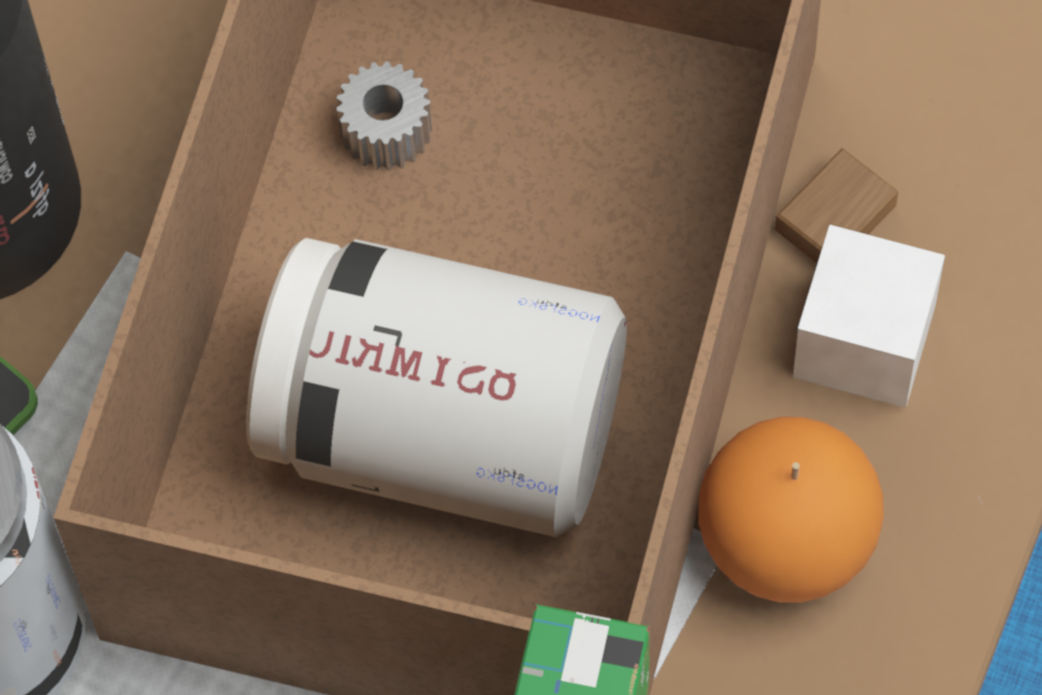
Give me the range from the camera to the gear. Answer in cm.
About 141 cm
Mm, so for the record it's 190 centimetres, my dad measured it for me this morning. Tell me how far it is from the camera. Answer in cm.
190 cm
